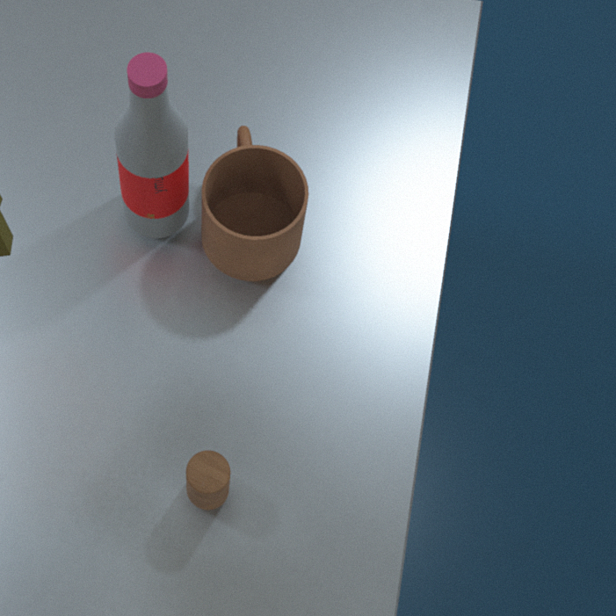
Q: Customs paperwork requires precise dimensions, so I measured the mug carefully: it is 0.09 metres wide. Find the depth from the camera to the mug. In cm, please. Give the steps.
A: True span ≈ 9.0 cm, as given
Opposite edges: (201, 195), (305, 213)
Span in pixels = √((305 - 201)² + (213 - 195)²) = 106 px
Focal length ≈ 1270 px
Depth = focal length × true span / span in pixels = 1270 × 9.0 / 106 = 107.8 cm
